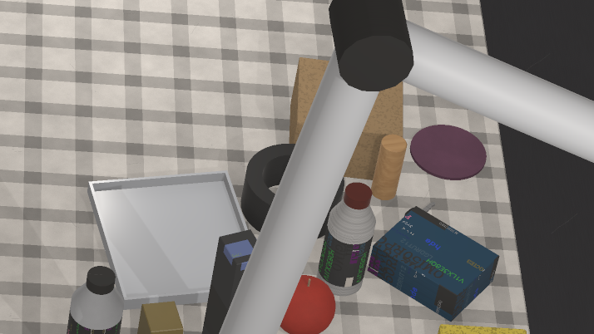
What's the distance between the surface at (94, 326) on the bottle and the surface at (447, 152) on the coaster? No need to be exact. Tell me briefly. It's about 2 ft.
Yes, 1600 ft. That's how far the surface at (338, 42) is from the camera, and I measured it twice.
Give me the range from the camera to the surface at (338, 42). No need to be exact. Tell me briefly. 1600 ft can't be right. It looks like about 9 ft.
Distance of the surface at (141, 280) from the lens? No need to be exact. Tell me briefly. The depth is 11 ft.
